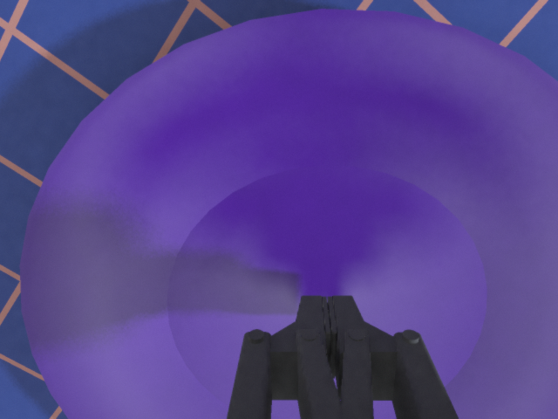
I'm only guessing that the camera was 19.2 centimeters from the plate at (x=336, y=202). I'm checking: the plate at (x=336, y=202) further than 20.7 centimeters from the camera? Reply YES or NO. NO
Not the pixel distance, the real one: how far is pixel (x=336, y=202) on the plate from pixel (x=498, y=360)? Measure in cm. Roughly 9.1 centimeters.
